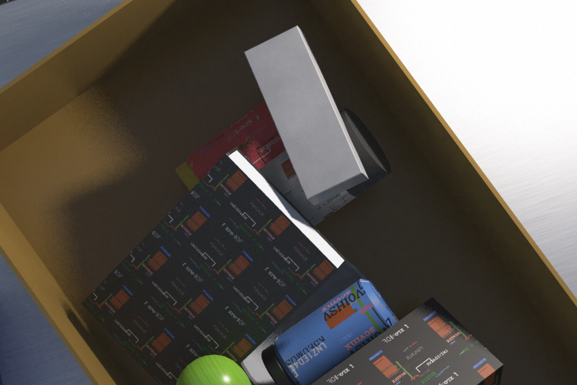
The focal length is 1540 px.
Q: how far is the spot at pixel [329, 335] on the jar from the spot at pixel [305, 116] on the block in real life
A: 0.7 ft
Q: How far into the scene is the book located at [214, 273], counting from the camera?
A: 4.7 ft
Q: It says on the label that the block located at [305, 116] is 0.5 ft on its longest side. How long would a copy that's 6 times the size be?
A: 3 ft
